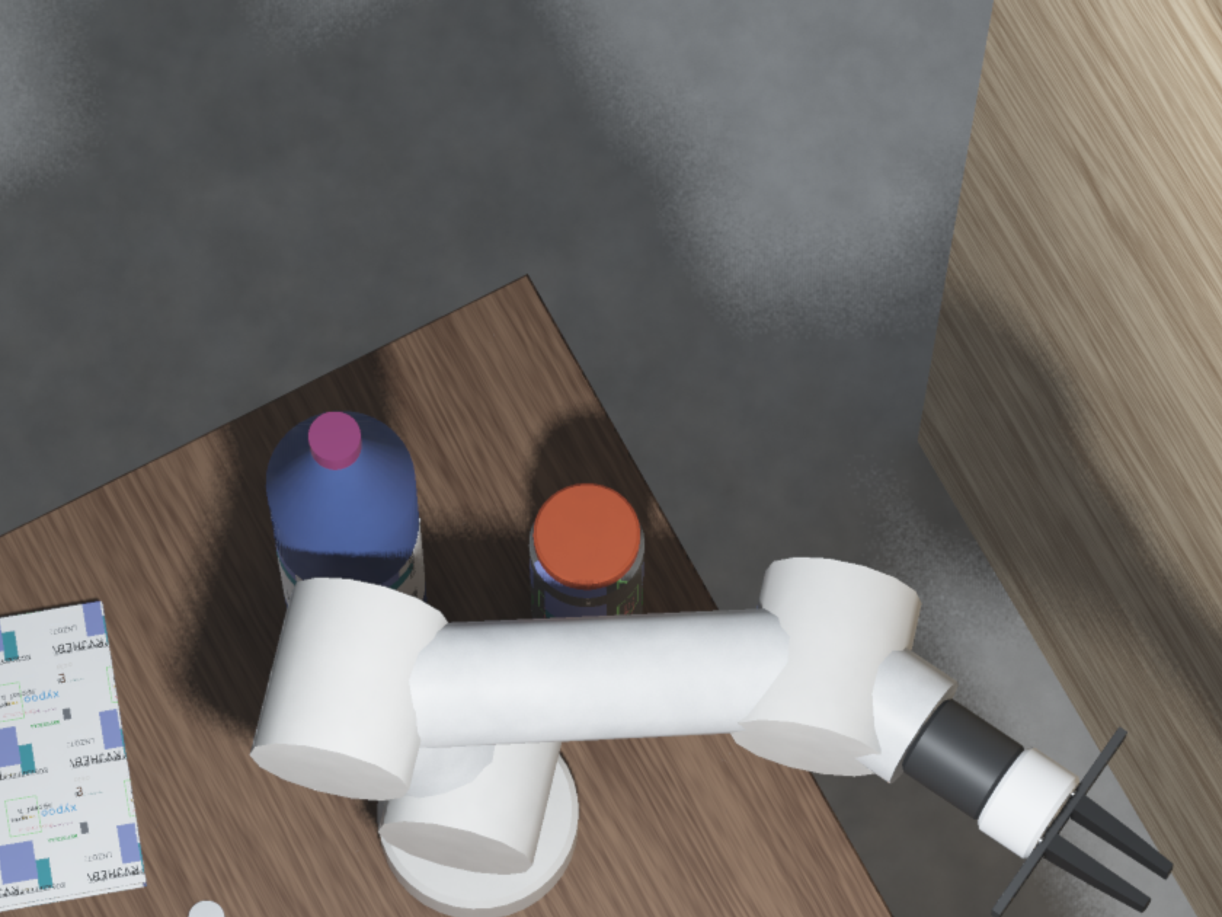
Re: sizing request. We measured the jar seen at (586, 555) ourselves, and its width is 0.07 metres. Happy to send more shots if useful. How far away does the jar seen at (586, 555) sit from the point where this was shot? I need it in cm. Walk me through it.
Actual size ≈ 7.0 cm (given)
Edges: (530, 550), (643, 550)
Size in the image = 643 - 530 = 113 px
Focal length ≈ 5320 px
Depth = focal length × actual size / size in the image = 5320 × 7.0 / 113 = 329.6 cm
